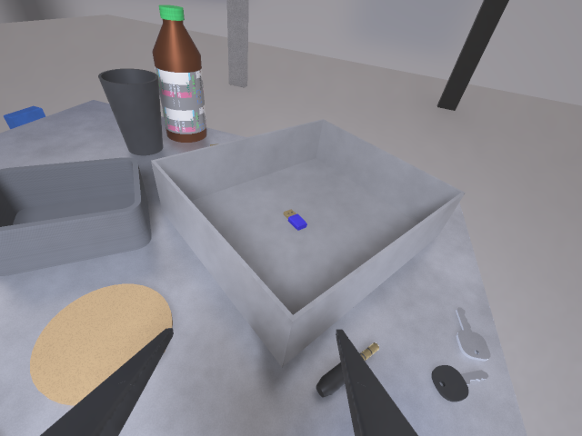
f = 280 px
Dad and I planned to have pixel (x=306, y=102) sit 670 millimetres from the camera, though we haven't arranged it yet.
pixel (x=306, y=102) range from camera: 2595 millimetres.
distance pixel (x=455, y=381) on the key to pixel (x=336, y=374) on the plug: 97 millimetres.
